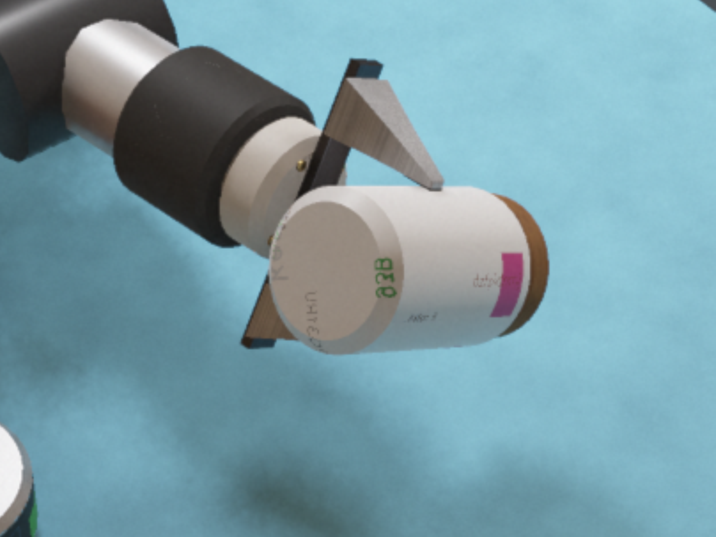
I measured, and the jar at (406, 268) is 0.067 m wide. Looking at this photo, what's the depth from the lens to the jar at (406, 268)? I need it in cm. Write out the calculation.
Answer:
True size ≈ 6.7 cm (your figure)
Edges: (409, 186), (409, 350)
Apparent size = 350 - 186 = 164 px
Focal length ≈ 2760 px
Depth = focal length * true size / apparent size = 2760 * 6.7 / 164 = 112.8 cm
